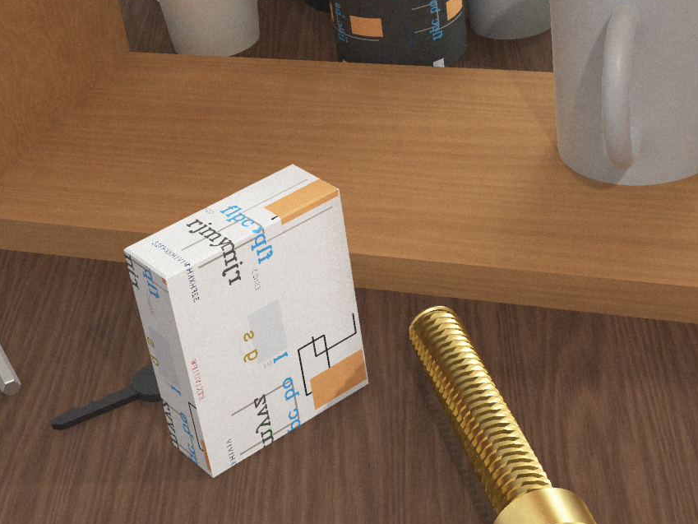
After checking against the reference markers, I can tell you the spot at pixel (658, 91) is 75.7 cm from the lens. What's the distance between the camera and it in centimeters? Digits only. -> 75.7
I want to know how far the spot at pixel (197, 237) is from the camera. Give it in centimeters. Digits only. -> 62.9
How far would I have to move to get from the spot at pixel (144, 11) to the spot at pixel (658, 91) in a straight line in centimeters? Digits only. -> 49.9
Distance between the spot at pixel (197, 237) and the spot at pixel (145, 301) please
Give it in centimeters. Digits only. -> 3.7
